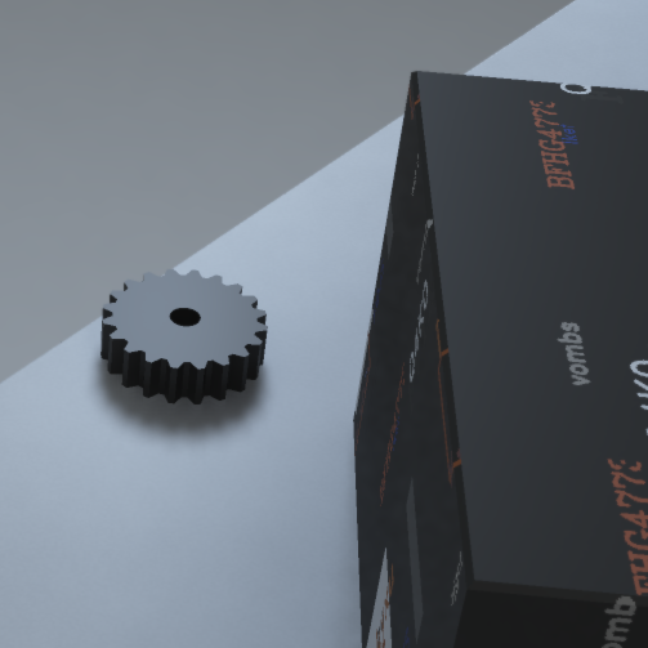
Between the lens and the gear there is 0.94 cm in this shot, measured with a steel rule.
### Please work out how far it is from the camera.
It looks closer to 34.6 cm, so I'd double-check that 0.94 cm.

